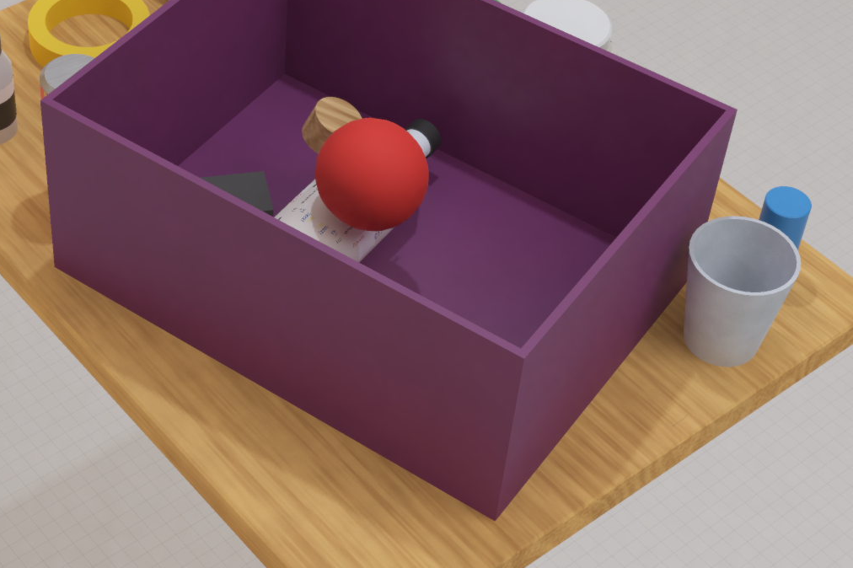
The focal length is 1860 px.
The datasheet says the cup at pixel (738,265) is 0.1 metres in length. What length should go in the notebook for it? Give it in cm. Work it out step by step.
True size ≈ 10.0 cm (your figure)
Answer: 10.0 cm
